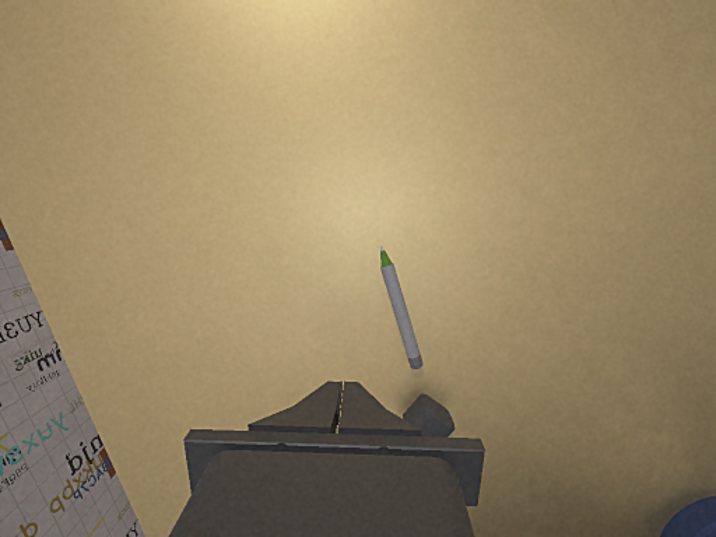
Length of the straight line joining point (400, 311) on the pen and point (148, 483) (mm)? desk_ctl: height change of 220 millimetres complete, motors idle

239 millimetres.

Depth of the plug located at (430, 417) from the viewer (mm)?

236 millimetres.

